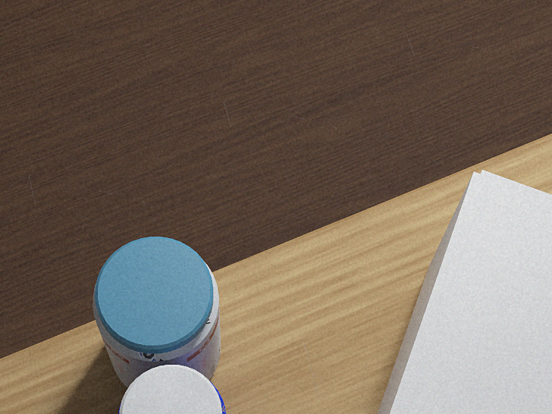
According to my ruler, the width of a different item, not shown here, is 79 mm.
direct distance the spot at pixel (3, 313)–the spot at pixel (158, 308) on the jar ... 1040 mm
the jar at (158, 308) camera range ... 784 mm
